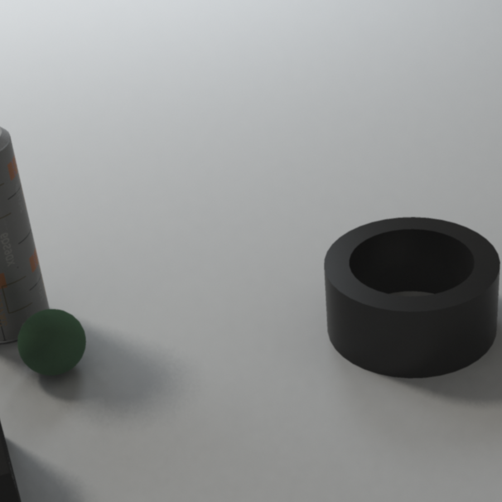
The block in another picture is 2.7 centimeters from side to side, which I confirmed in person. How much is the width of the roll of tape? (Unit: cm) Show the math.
Depth ≈ 61.6 cm
Edges: (326, 297), (498, 297)
Size in the image = 498 − 326 = 172 px
Focal length ≈ 1030 px
True size = depth × size in the image ÷ focal length = 61.6 × 172 ÷ 1030 = 10.3 cm
